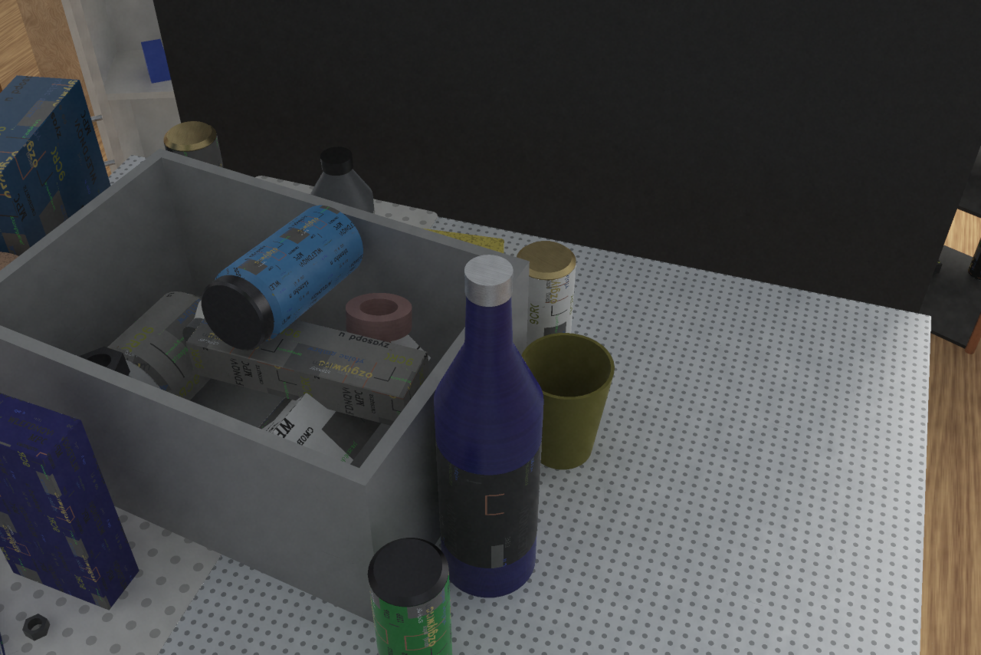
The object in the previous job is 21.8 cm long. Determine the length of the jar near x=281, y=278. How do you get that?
Distance ≈ 85.4 cm
Opposite edges: (212, 331), (353, 225)
Apparent size = √((353 - 212)² + (331 - 225)²) = 176 px
Focal length ≈ 1050 px
Physical size = distance · apparent size / focal length = 85.4 · 176 / 1050 = 14.3 cm
